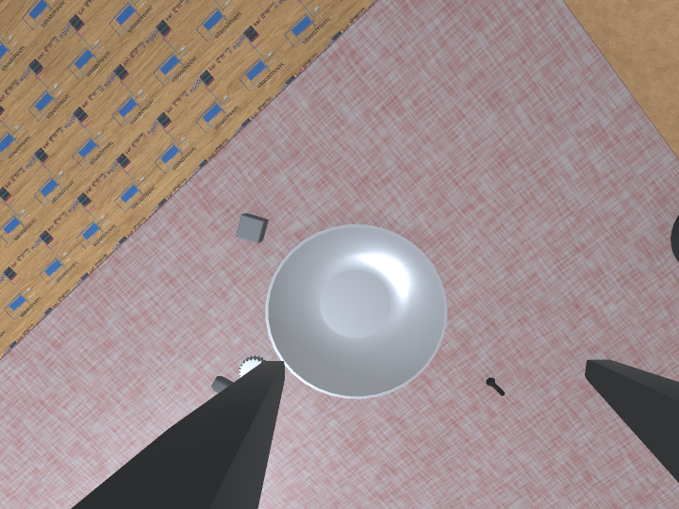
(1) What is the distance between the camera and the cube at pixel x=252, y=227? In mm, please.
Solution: 392
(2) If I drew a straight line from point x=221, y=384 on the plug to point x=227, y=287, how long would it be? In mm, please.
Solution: 115
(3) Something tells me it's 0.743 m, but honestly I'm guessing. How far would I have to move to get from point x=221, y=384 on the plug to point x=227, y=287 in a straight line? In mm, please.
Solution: 115
